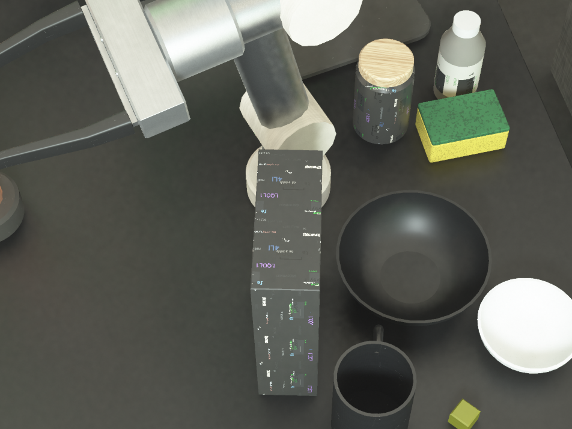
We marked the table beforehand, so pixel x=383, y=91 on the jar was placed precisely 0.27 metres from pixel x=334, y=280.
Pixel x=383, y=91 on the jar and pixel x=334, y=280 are 0.27 metres apart.
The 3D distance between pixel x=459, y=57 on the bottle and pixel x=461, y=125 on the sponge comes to 0.1 metres.
